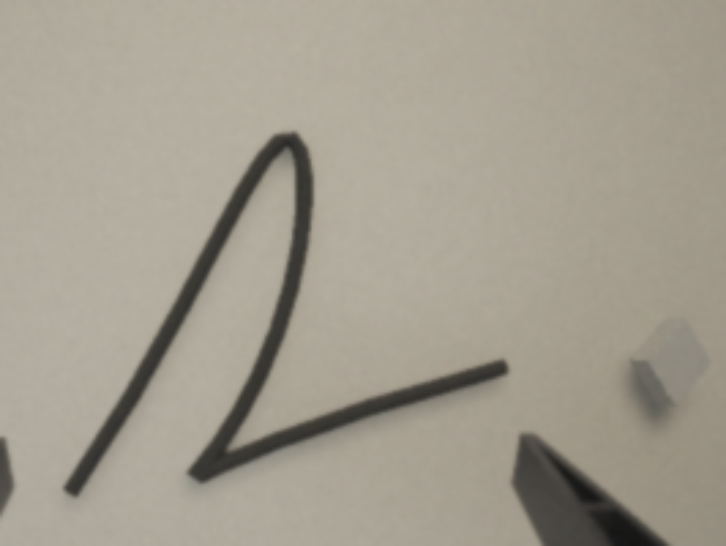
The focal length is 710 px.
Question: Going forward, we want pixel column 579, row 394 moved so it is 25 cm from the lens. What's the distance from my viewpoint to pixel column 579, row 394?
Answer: About 26.4 cm from the camera.

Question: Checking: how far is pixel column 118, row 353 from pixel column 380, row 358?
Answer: Just about 9 cm.

